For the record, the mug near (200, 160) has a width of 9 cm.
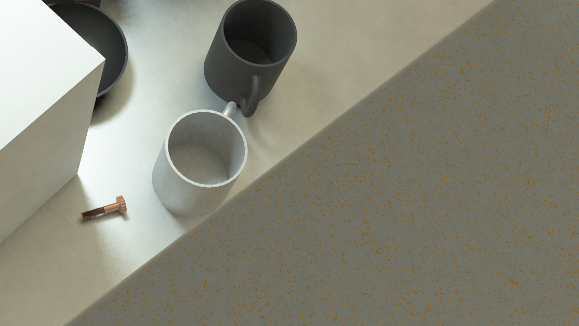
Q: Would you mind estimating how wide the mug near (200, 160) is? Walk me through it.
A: Actual size = 9.0 cm (as stated)
Answer: 9.0 cm
